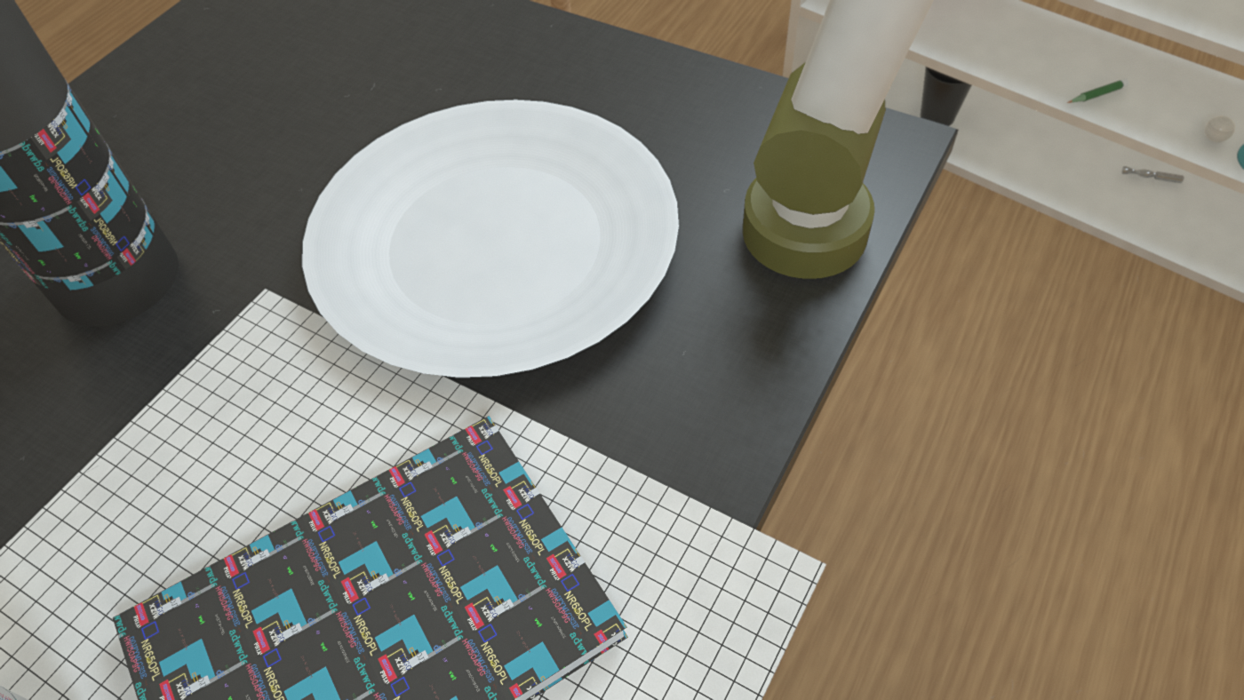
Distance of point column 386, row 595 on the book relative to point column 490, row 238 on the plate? 27.7 cm.
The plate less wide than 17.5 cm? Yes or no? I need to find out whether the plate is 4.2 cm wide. No.
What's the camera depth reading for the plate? 67.8 cm.
